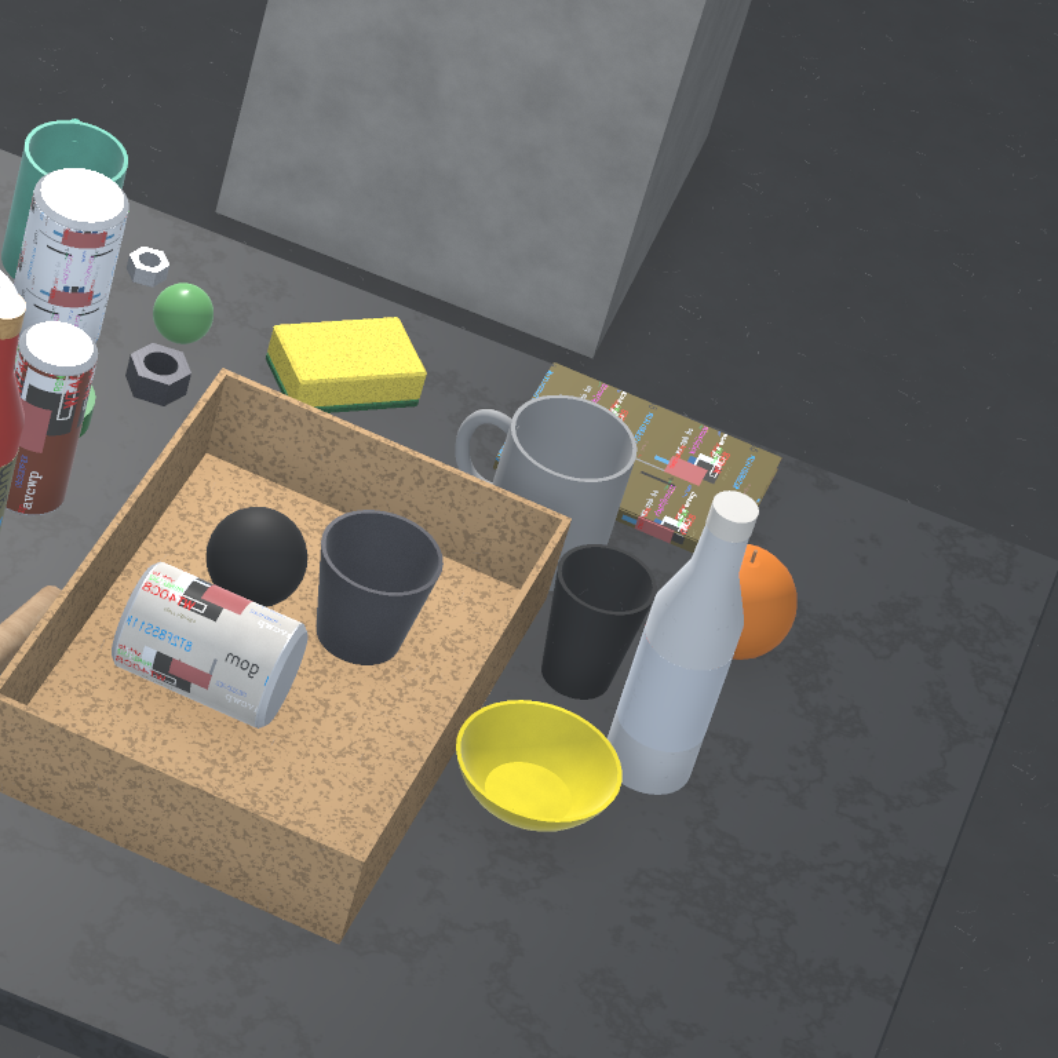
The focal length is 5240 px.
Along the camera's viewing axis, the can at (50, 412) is 3.5 m out.
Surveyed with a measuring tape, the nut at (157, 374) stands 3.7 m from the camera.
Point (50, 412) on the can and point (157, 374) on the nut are 0.2 m apart.
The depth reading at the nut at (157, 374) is 3.7 m.
